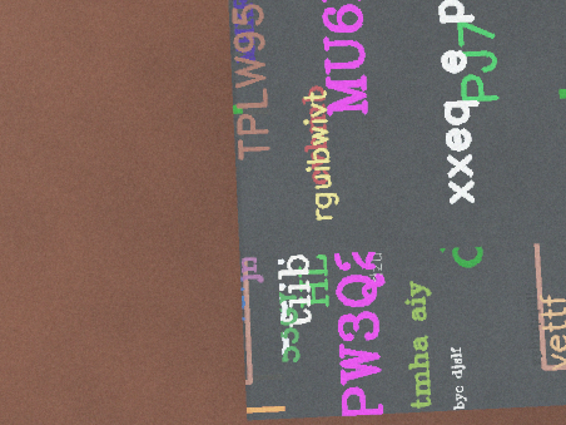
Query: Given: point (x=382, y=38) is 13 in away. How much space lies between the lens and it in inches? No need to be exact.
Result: 13 in
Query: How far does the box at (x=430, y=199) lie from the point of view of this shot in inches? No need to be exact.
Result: 13 in
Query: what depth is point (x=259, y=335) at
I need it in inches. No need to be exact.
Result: 13 in
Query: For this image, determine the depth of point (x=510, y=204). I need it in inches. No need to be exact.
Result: 13 in
